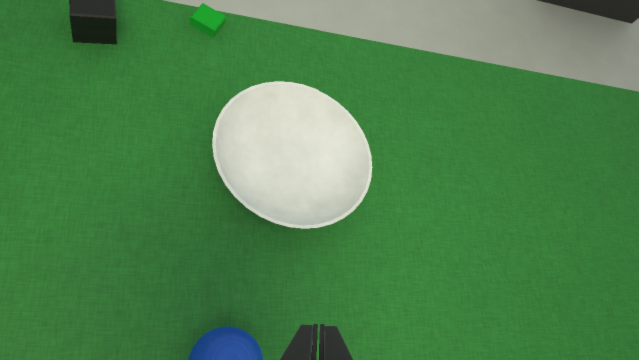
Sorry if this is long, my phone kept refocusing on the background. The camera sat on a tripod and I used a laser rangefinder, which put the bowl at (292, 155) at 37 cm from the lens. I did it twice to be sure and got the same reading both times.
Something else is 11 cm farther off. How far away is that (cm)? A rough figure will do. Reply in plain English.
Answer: Going by the figure you gave, it's 48 cm.
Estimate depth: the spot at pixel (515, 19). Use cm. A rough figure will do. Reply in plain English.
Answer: The camera is 129 cm from the spot at pixel (515, 19).
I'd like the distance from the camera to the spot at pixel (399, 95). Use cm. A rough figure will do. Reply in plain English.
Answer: The depth is 44 cm.
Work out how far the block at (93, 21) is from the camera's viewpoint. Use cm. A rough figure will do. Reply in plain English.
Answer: It's 34 cm away.
